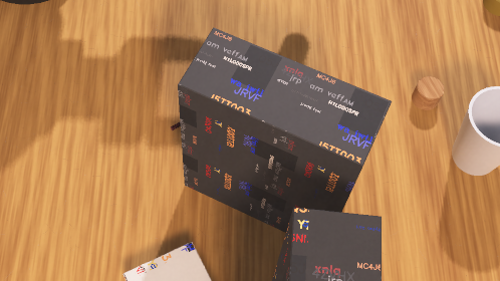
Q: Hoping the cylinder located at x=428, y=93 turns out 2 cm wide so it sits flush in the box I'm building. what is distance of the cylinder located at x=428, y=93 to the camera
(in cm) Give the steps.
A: True size ≈ 2.7 cm
Edges: (415, 87), (439, 99)
Size in pixels = √((439 - 415)² + (99 - 87)²) = 27 px
Focal length ≈ 700 px
Depth = focal length × true size / size in pixels = 700 × 2.7 / 27 = 70.0 cm
